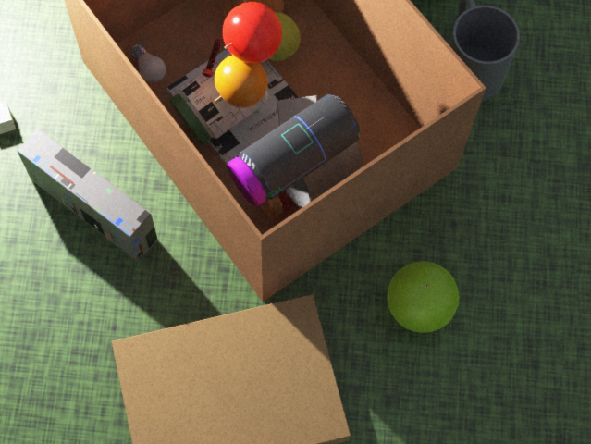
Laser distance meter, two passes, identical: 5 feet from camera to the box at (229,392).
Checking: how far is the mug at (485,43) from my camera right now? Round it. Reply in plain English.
That's 6 feet.
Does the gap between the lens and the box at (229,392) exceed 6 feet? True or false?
False.
